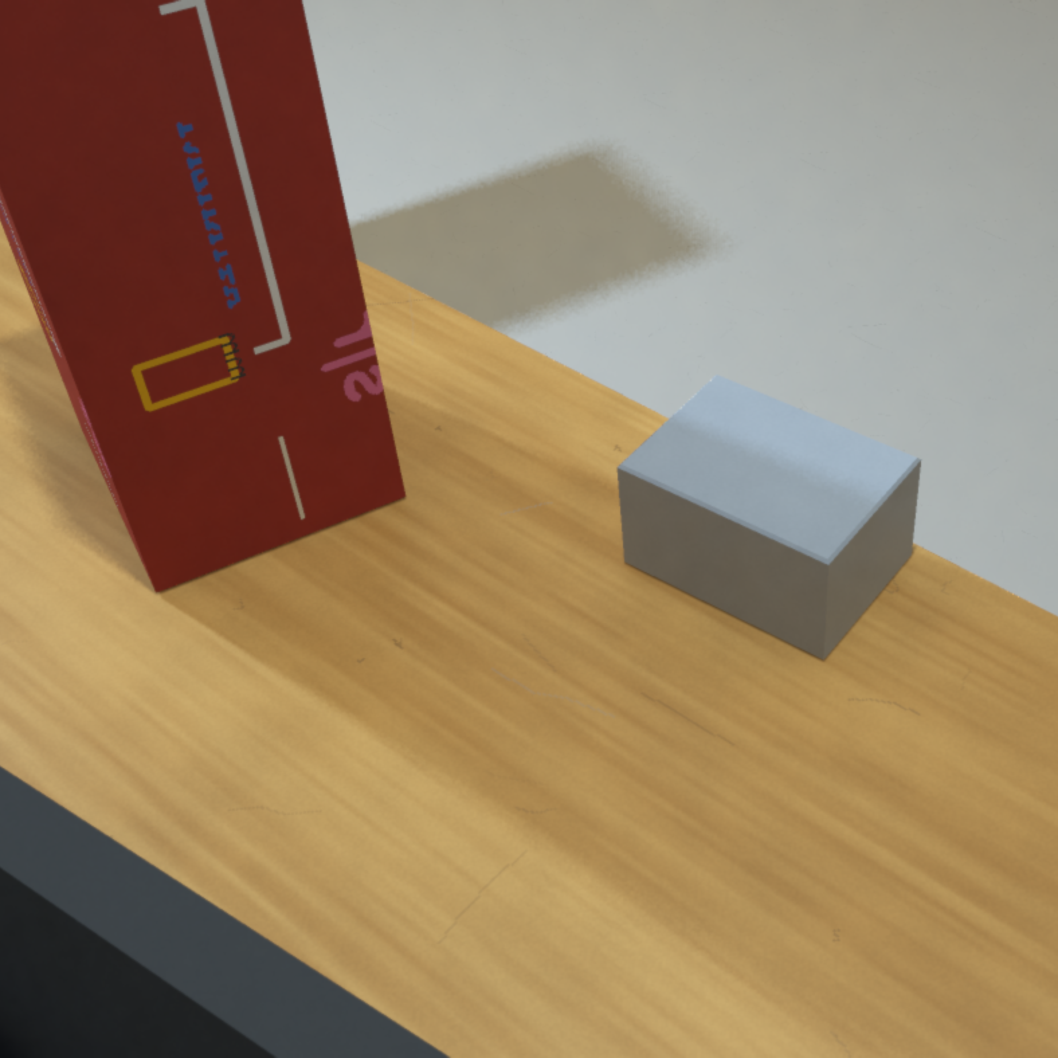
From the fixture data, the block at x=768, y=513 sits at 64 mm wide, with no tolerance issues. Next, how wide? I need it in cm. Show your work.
Real size = 6.4 cm (your figure)
So the width is 6.4 cm.
